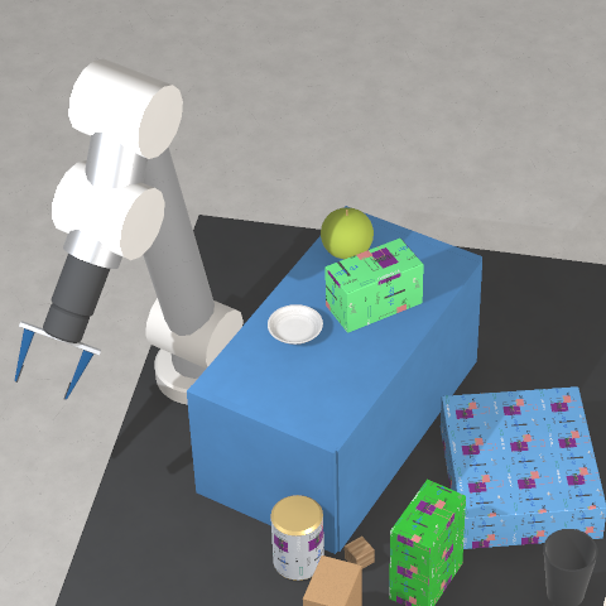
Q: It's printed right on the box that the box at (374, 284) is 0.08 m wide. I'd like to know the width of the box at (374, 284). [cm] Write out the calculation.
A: Actual size: about 8.0 cm (from the question)
No estimate is needed, so the answer is 8.0 cm.
